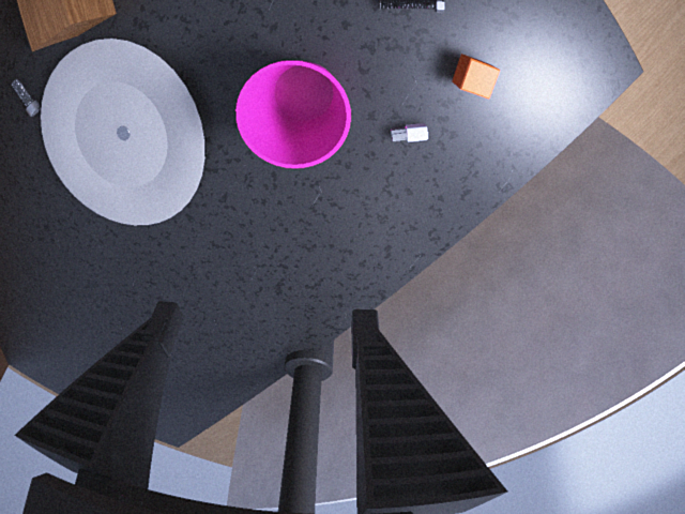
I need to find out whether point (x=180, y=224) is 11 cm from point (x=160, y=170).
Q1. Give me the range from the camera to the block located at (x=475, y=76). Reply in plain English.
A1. The distance from the camera to the block located at (x=475, y=76) is 26.1 cm.

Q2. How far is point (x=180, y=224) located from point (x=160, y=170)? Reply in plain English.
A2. Measured in 3D, the distance from point (x=180, y=224) to point (x=160, y=170) is 8.2 cm.

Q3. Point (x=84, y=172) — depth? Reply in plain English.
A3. In camera coordinates, point (x=84, y=172) has a depth of 34.8 cm.

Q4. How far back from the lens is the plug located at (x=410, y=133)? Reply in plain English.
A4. The depth of the plug located at (x=410, y=133) is 31.9 cm.

